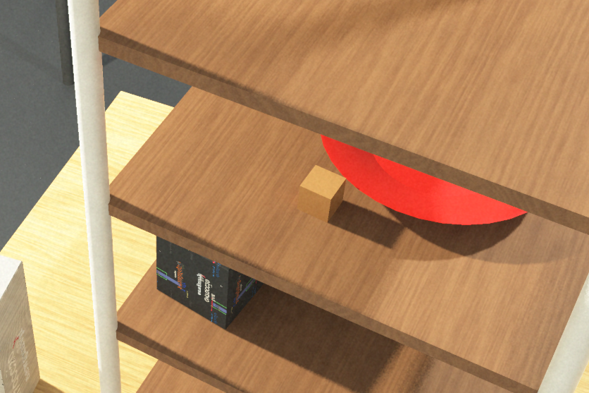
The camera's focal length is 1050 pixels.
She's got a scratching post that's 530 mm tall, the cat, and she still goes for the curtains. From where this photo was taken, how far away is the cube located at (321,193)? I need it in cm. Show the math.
Real size ≈ 3.1 cm
Edges: (301, 184), (341, 202)
Apparent size = √((341 - 301)² + (202 - 184)²) = 44 px
Depth = focal length × real size / apparent size = 1050 × 3.1 / 44 = 74.0 cm
